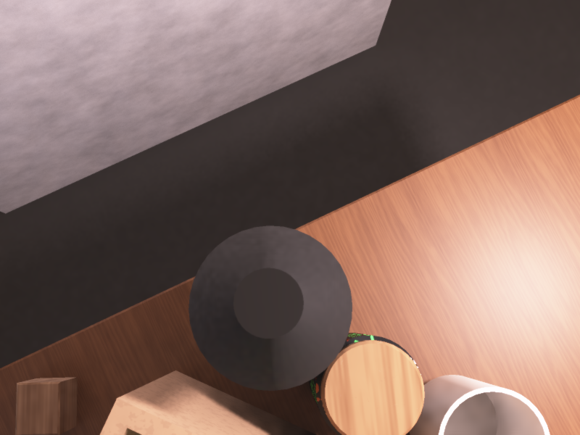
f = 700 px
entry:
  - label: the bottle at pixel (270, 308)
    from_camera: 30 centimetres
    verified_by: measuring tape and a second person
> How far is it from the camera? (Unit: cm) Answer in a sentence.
Along the camera's viewing axis, the bottle at pixel (270, 308) is 30 centimetres out.
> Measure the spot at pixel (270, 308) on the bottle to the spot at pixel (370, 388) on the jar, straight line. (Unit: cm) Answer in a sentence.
Measured point to point, the spot at pixel (270, 308) on the bottle and the spot at pixel (370, 388) on the jar are 17.9 centimetres apart.
